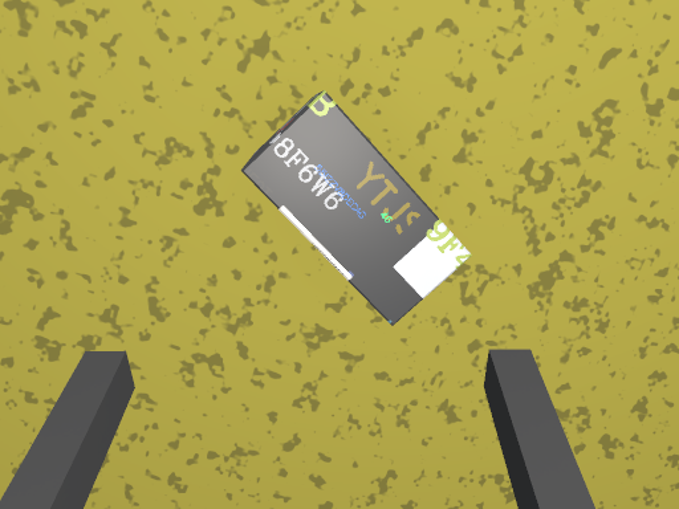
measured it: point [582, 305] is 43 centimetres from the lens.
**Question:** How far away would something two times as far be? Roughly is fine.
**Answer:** That comes to 86 centimetres.

